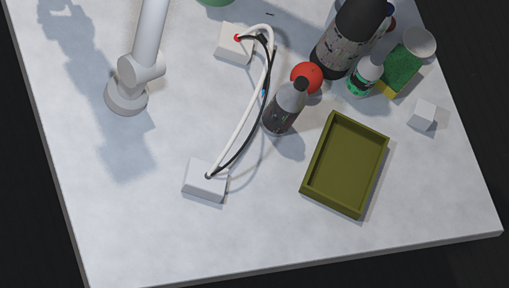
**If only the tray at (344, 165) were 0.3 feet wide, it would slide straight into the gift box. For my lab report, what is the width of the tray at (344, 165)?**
0.5 feet.

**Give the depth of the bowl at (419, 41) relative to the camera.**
14.2 feet.

